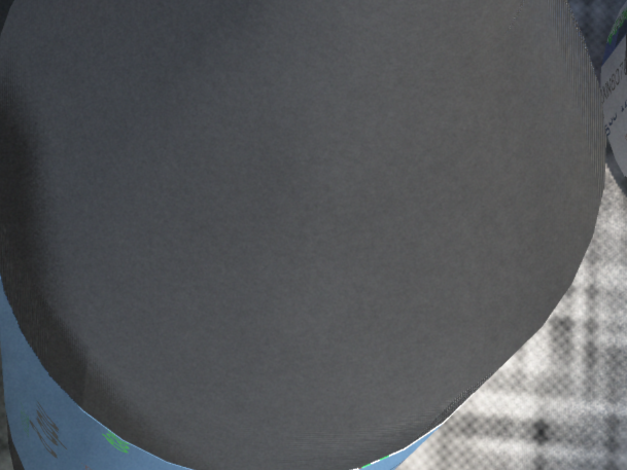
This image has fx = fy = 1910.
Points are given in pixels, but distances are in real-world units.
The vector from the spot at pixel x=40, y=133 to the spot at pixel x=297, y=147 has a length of 40 millimetres.
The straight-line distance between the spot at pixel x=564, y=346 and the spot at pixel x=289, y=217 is 241 millimetres.
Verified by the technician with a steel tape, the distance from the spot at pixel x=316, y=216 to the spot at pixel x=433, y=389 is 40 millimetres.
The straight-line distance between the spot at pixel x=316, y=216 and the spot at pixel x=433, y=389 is 40 millimetres.
